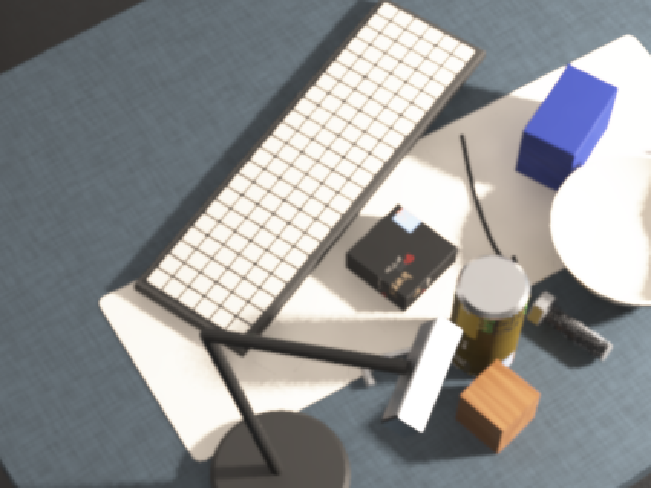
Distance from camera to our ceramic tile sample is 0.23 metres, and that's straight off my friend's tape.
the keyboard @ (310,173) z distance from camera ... 1.65 metres.
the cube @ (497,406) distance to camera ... 1.48 metres.
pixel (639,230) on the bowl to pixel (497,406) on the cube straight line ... 0.27 metres.
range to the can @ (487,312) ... 1.45 metres.
